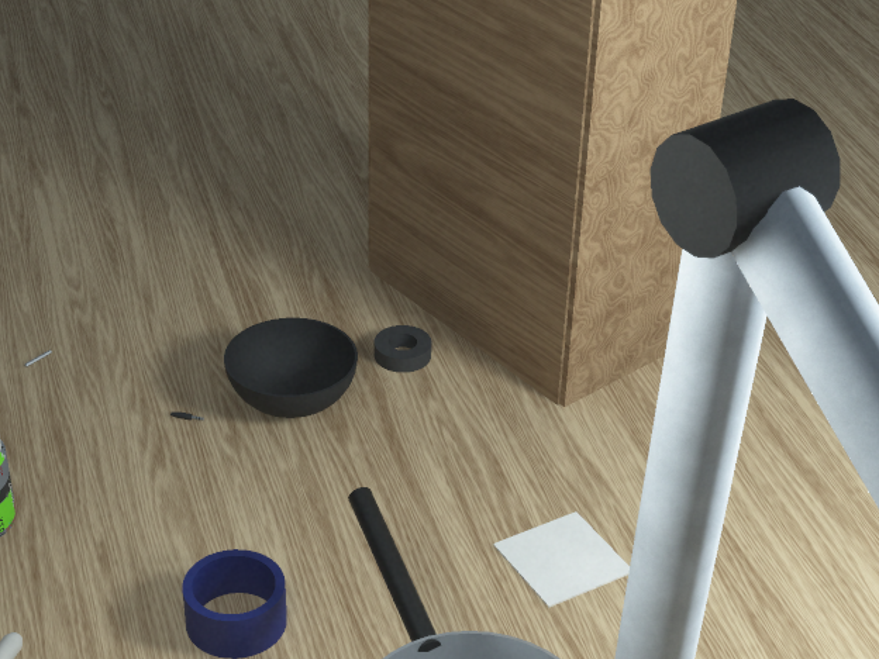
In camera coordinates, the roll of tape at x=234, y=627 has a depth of 151cm.
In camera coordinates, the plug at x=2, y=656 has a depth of 151cm.
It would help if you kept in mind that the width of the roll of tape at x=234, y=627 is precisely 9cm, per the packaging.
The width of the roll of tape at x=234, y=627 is 9cm.
